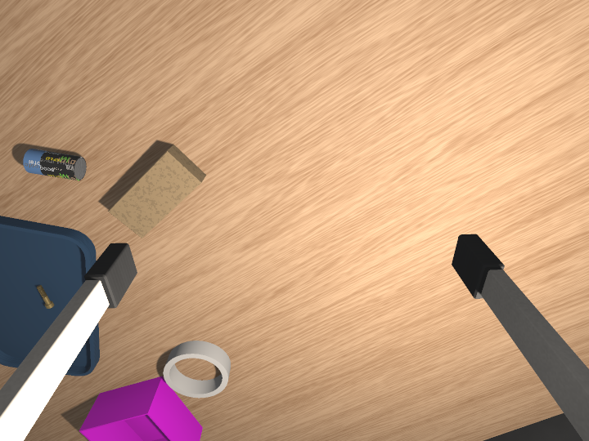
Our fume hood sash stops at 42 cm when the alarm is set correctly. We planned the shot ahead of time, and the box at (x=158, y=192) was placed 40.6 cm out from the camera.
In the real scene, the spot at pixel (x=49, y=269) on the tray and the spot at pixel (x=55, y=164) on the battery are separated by 17.3 cm, point to point.
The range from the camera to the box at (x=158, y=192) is 40.6 cm.
